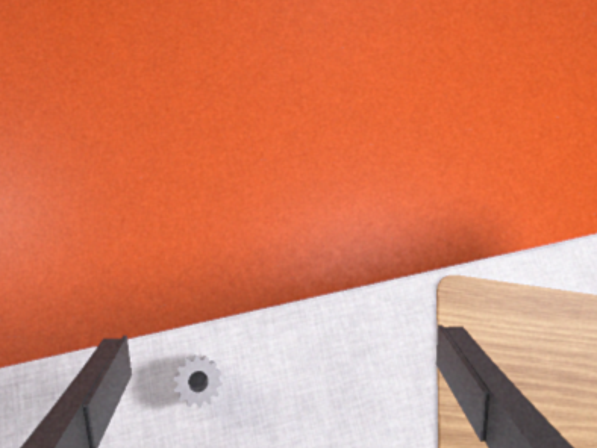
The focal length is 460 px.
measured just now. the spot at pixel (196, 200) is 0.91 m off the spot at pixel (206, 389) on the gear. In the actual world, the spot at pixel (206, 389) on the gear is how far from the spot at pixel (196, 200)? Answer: 0.91 m
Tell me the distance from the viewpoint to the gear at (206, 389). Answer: Approx. 0.228 m
